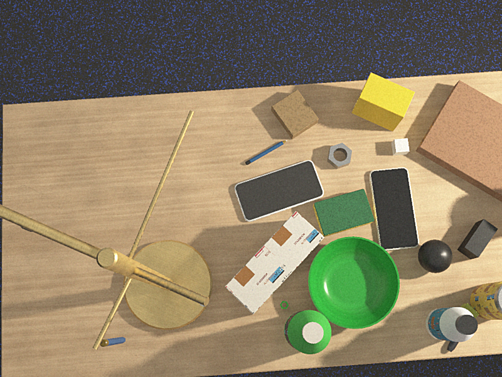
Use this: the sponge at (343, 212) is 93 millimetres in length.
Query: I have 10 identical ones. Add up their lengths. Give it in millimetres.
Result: 930 millimetres
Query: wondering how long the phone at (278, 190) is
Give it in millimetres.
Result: ~146 millimetres
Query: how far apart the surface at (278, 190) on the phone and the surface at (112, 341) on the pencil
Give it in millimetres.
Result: ~441 millimetres
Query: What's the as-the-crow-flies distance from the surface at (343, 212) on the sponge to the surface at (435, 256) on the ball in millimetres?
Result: ~166 millimetres
